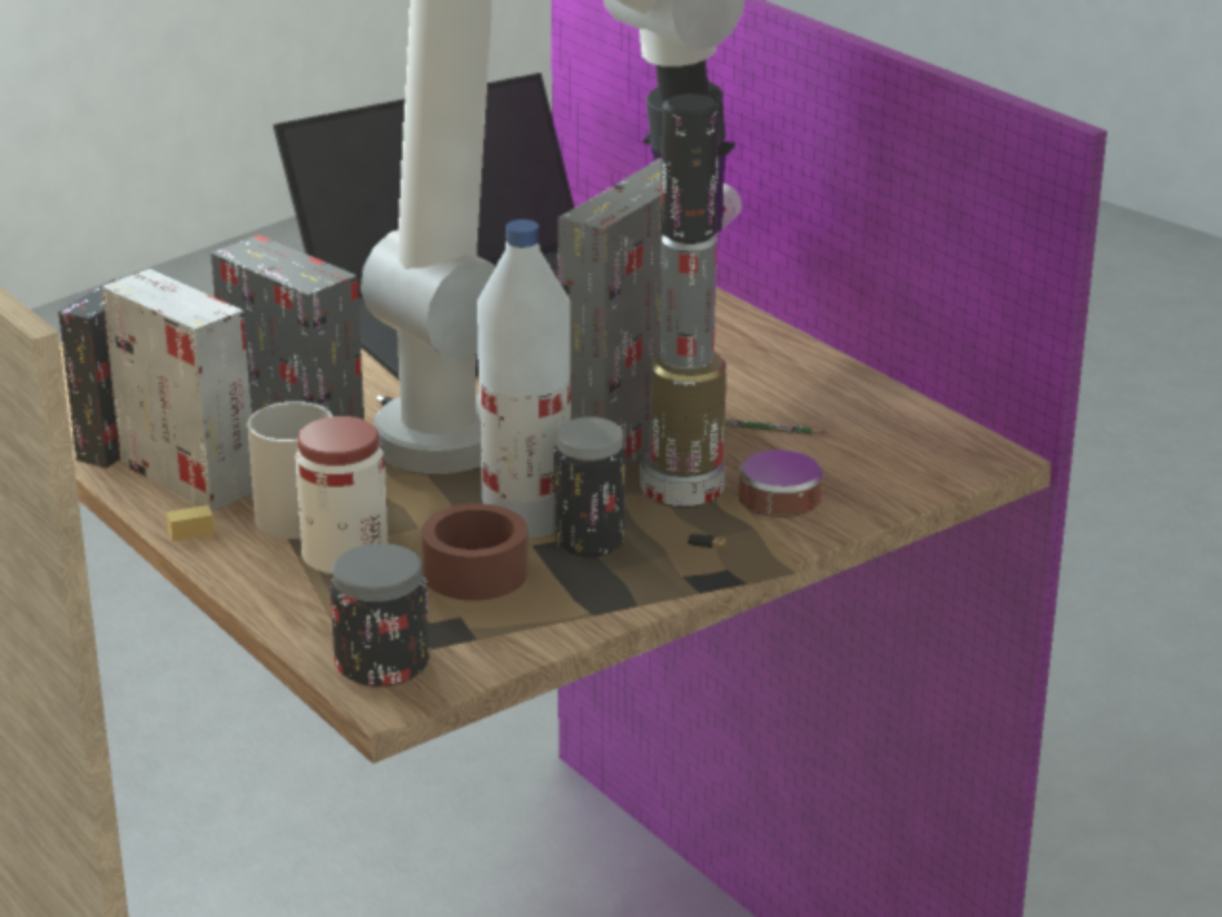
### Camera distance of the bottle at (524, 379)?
2.23 m.

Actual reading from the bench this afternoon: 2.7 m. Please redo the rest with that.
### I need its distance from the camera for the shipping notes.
2.7 m.

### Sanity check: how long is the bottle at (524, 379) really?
0.36 m.

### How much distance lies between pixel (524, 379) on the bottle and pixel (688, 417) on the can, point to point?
0.22 m.

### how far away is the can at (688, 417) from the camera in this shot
2.81 m.

